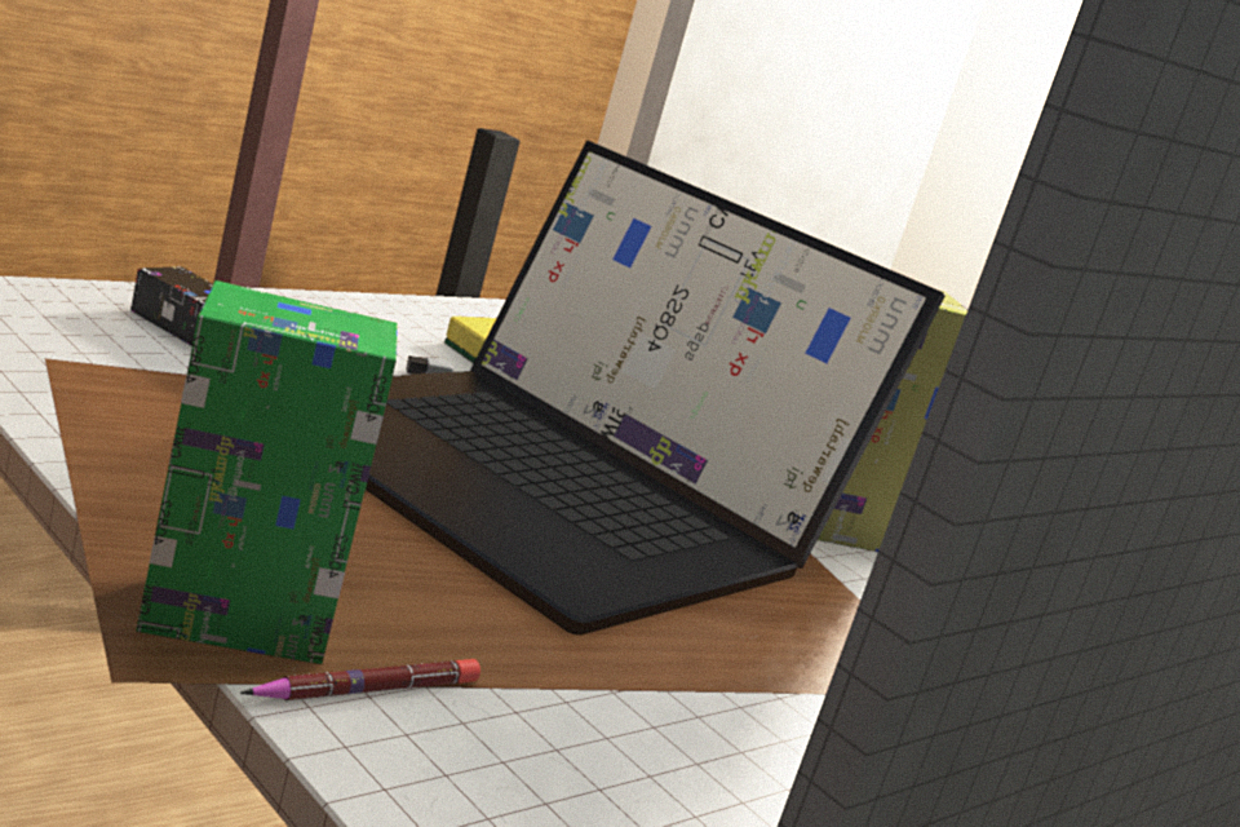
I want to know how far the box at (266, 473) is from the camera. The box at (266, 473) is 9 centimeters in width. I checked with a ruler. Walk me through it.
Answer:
Physical size ≈ 9.0 cm (given)
Opposite edges: (171, 455), (364, 493)
Apparent size = √((364 - 171)² + (493 - 455)²) = 197 px
Focal length ≈ 1480 px
Distance = focal length × physical size / apparent size = 1480 × 9.0 / 197 = 67.6 cm
